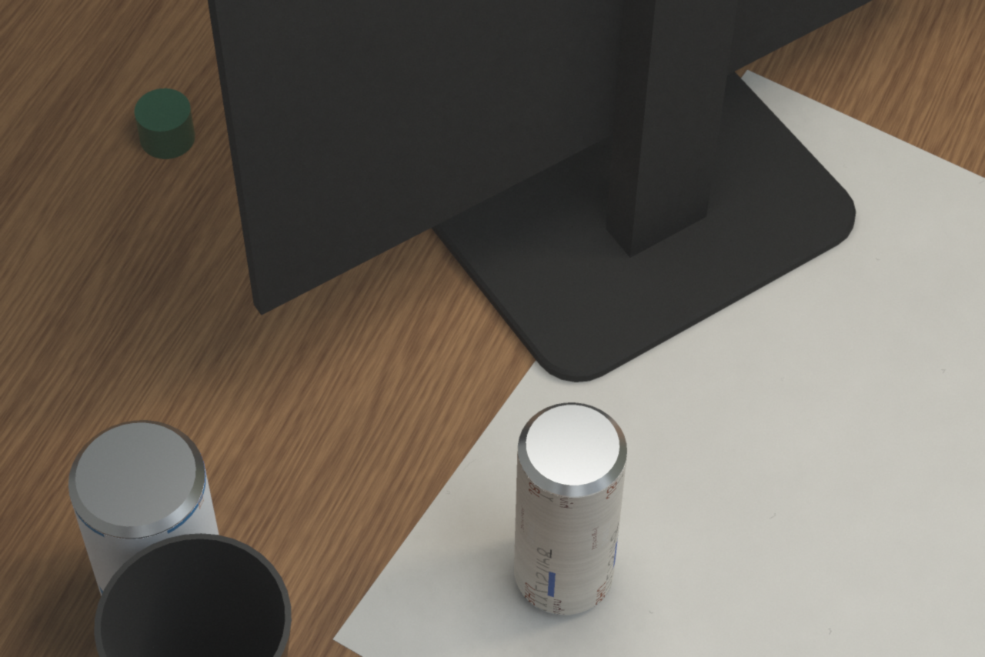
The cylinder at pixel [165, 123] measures 32 mm across.
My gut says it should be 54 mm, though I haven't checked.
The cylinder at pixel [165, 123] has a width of 32 mm.
